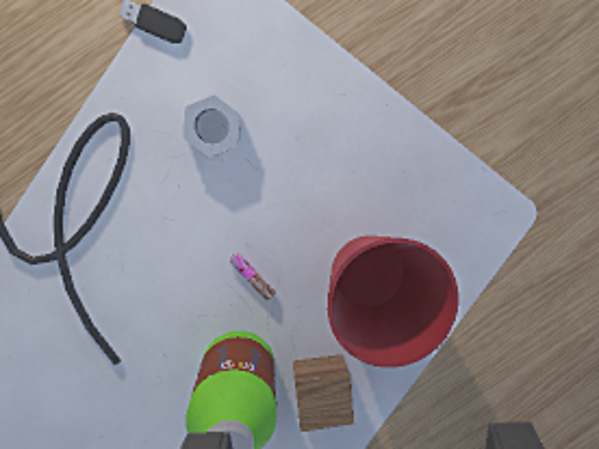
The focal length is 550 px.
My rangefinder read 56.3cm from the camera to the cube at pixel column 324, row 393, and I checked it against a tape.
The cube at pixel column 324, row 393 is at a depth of 56.3cm.
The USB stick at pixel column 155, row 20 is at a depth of 55.2cm.
